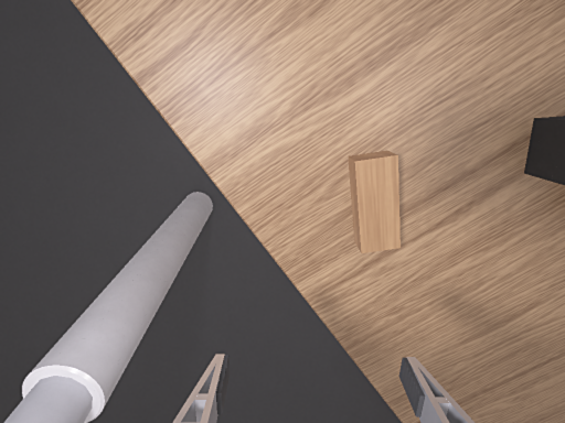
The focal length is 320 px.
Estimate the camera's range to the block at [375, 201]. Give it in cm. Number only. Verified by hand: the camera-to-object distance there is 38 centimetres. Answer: 38
